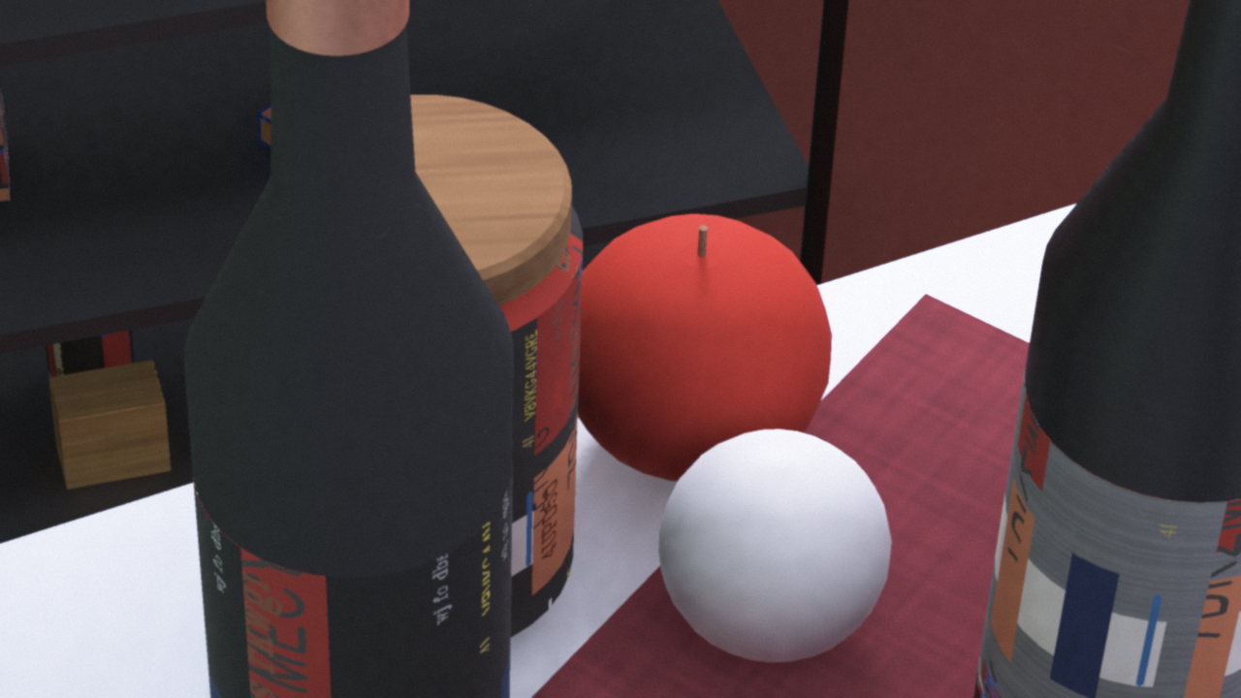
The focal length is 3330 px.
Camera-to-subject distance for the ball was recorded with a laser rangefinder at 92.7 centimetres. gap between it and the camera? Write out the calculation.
Distance ≈ 92.7 cm, as given
So the depth is 92.7 cm.
